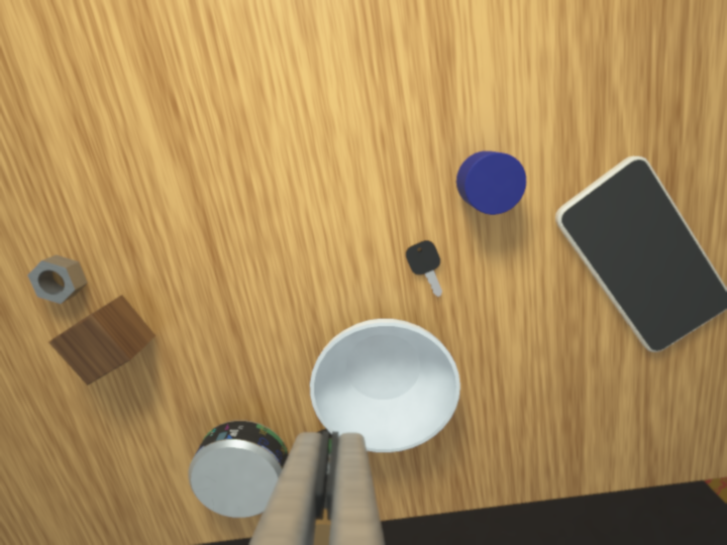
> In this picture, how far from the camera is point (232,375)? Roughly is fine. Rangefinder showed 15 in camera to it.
15 in
